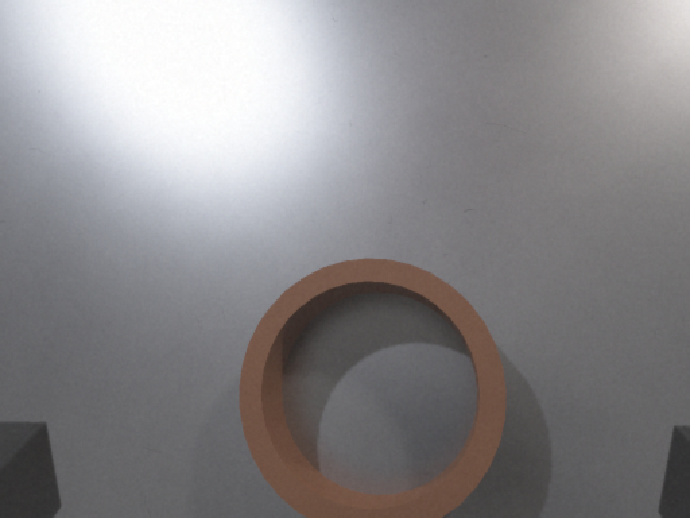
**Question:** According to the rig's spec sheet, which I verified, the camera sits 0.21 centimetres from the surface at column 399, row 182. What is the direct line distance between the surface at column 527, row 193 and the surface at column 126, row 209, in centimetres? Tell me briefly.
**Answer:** Around 18 centimetres.

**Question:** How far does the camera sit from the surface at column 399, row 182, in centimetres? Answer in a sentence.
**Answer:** Roughly 23 centimetres. The 0.21 centimetres figure must have the wrong number or unit.

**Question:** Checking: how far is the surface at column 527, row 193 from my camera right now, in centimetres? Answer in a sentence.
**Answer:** The depth is 22 centimetres.

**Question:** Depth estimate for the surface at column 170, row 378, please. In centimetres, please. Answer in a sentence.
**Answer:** The camera is 23 centimetres from the surface at column 170, row 378.

